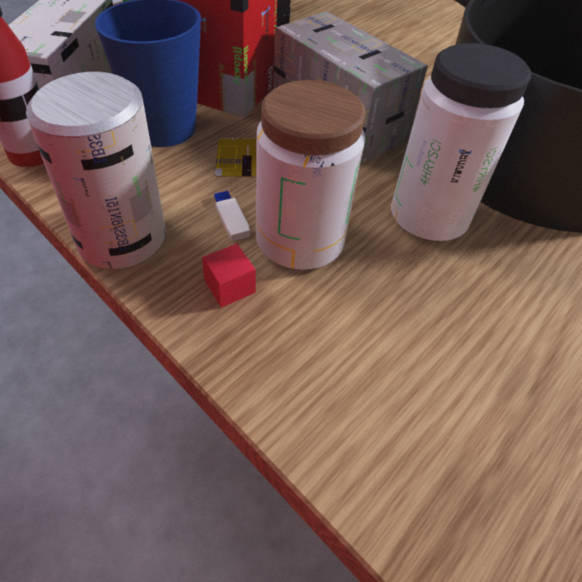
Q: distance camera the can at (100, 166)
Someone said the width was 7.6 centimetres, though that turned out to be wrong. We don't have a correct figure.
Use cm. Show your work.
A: Physical span: about 6.3 cm
Edge pixels: (54, 187), (151, 151)
Span in the image = sqrt((151 - 54)^2 + (187 - 151)^2) = 103 px
Focal length: about 500 px
Distance from the camera = focal length * physical span / span in the image = 500 * 6.3 / 103 = 30.6 cm
